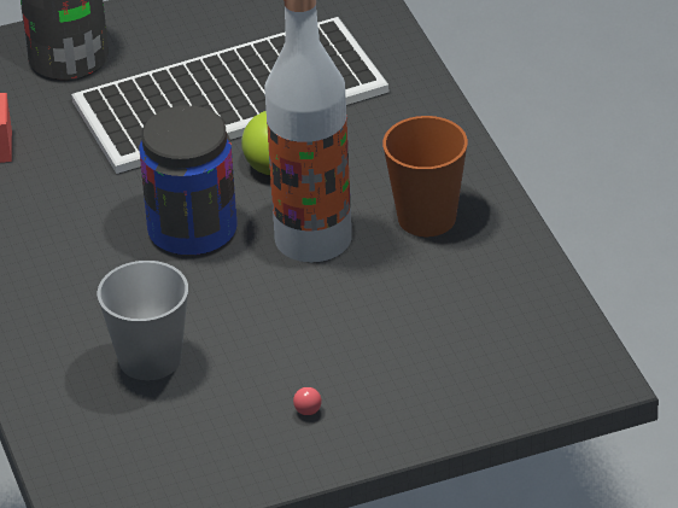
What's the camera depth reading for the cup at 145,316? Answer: 2.9 m
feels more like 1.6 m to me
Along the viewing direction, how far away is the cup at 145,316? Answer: 2.9 m
